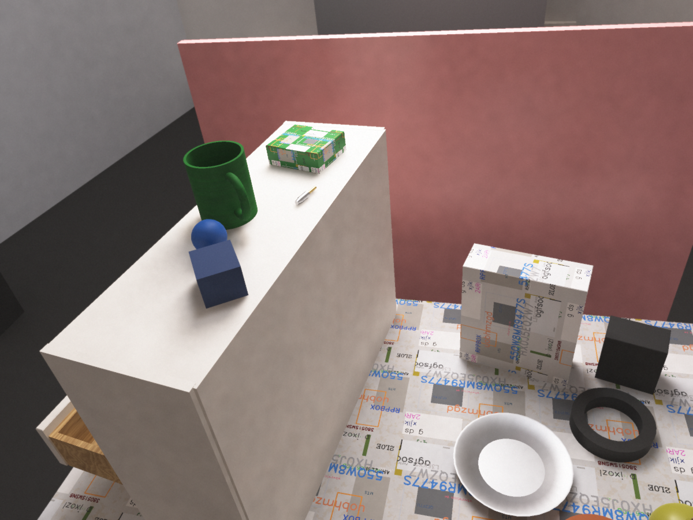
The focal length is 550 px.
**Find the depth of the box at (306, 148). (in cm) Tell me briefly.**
I'd estimate 72.4 cm.

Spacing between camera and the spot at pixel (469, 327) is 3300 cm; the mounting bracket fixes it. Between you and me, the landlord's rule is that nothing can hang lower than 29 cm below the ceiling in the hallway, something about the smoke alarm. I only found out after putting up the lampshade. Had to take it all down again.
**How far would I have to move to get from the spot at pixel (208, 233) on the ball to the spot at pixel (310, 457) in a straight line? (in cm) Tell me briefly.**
Around 33.5 cm, point to point.

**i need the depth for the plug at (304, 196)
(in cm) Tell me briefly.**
Looks like 66.9 cm.

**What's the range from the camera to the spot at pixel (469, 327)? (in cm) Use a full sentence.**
Roughly 88.1 cm. The 3300 cm figure must have the wrong number or unit.

